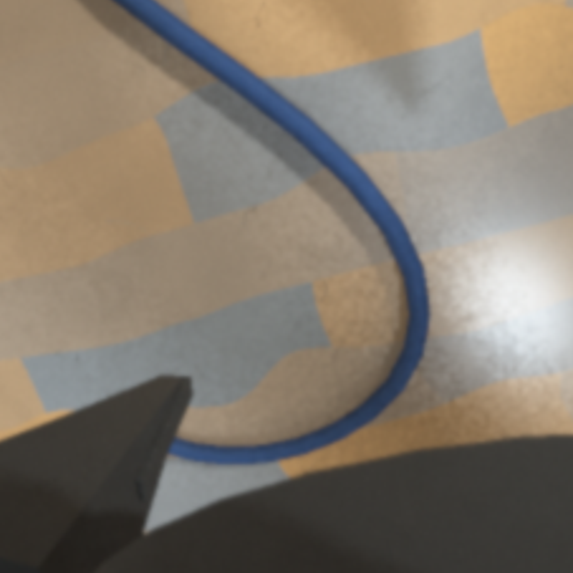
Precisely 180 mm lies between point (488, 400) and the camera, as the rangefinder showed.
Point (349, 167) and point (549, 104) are 55 mm apart.
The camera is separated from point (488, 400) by 180 mm.
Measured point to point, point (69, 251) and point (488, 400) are 131 mm apart.
